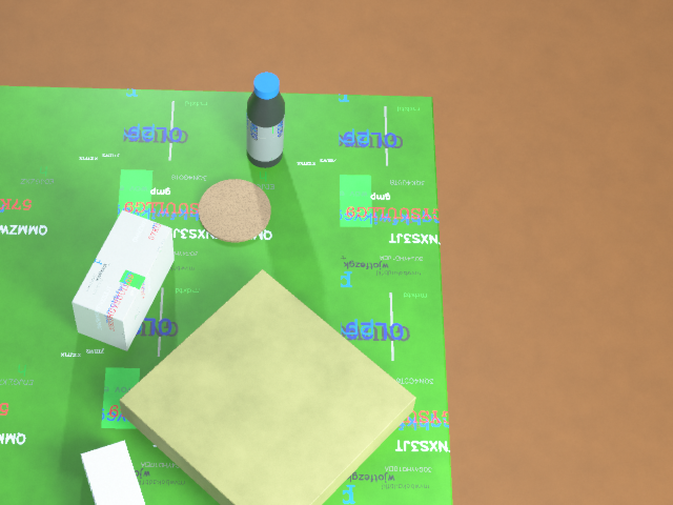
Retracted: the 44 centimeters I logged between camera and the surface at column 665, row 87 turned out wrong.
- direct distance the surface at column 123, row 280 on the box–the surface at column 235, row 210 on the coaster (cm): 20
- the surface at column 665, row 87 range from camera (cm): 303
